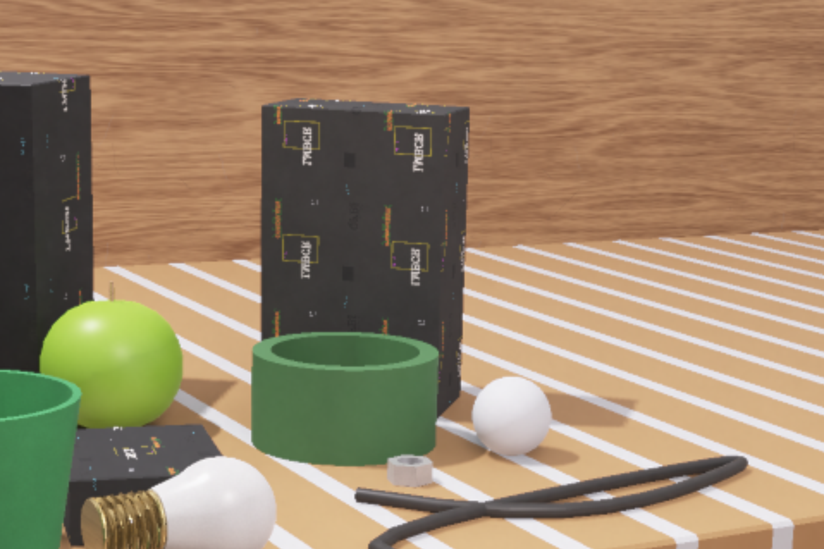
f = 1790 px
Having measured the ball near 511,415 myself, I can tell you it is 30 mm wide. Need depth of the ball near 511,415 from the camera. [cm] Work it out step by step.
Physical span ≈ 3.0 cm (your figure)
Opposite edges: (473, 416), (549, 416)
Span in the image = 549 − 473 = 76 px
Depth = focal length × physical span / span in the image = 1790 × 3.0 / 76 = 70.7 cm
